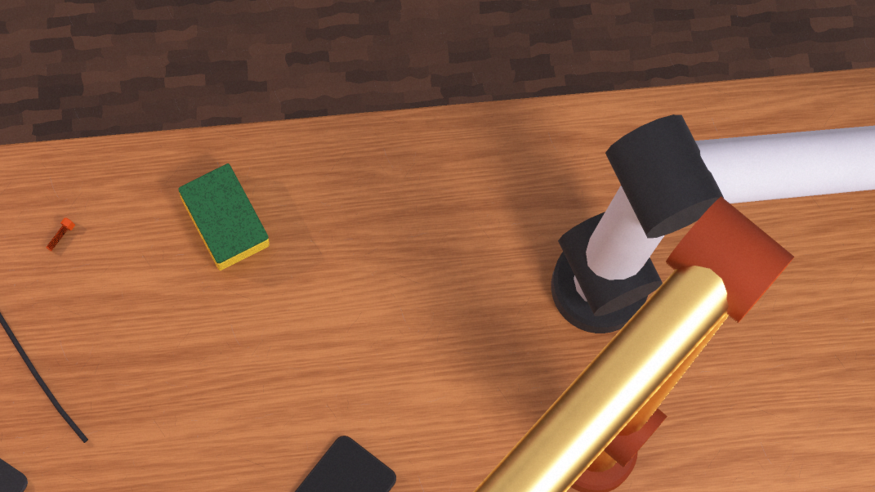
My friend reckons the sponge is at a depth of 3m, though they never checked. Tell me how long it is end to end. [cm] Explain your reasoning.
Depth: about 214.2 cm
Edges: (202, 175), (245, 257)
Span in pixels = sqrt((245 - 202)^2 + (257 - 175)^2) = 93 px
Focal length: about 2060 px
Real span = depth * span in pixels / focal length = 214.2 * 93 / 2060 = 9.7 cm
